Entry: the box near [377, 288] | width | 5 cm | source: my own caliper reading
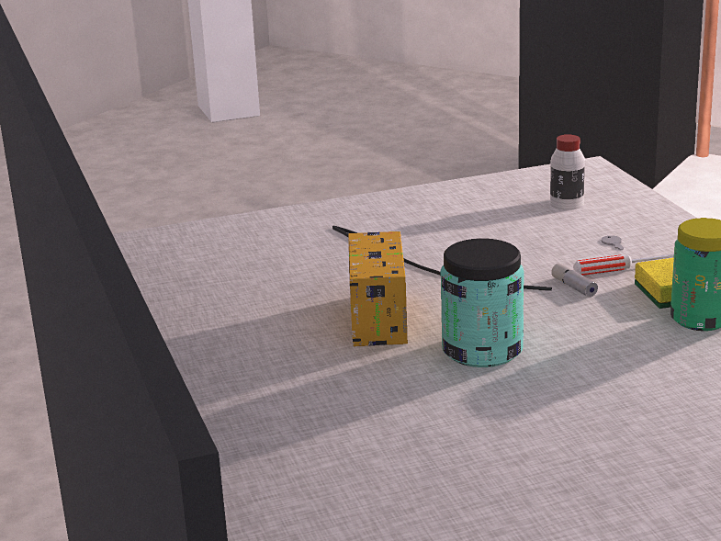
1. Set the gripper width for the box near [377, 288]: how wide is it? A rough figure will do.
5 cm
